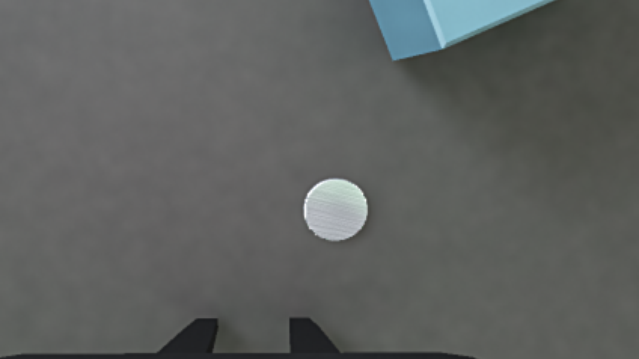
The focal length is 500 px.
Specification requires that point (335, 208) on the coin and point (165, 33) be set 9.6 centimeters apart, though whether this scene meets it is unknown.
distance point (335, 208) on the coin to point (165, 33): 7.5 centimeters
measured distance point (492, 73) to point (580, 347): 9.5 centimeters
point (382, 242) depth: 16.2 centimeters
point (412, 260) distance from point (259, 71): 7.7 centimeters
